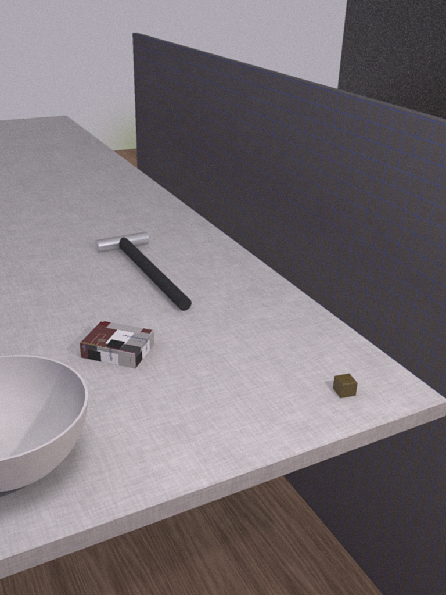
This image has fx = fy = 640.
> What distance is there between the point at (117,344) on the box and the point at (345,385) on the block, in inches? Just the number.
13.3
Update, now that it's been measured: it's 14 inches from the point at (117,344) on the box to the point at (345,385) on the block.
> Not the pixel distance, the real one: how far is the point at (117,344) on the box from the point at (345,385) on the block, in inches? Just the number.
14
